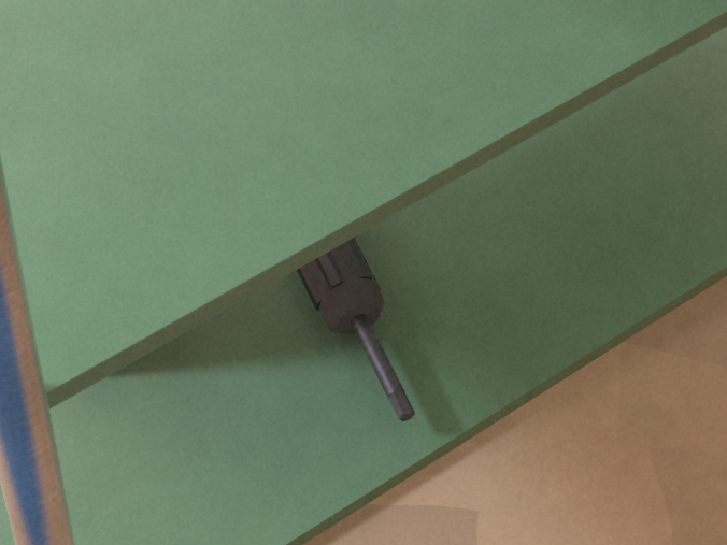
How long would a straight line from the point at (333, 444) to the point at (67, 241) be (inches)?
about 7.3 in

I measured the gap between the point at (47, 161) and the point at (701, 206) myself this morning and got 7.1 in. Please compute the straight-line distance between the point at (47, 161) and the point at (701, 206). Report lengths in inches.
7.1 in

